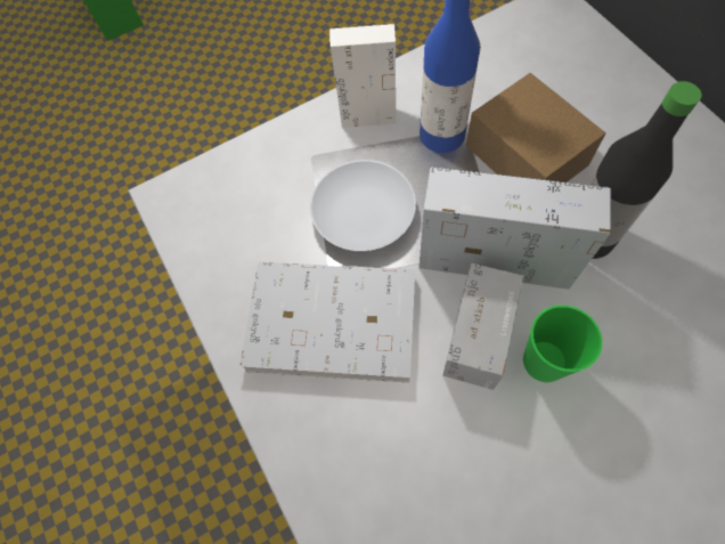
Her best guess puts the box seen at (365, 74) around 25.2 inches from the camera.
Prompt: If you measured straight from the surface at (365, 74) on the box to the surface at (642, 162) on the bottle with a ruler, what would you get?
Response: 16.2 inches.

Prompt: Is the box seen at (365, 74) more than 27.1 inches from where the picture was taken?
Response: Yes.

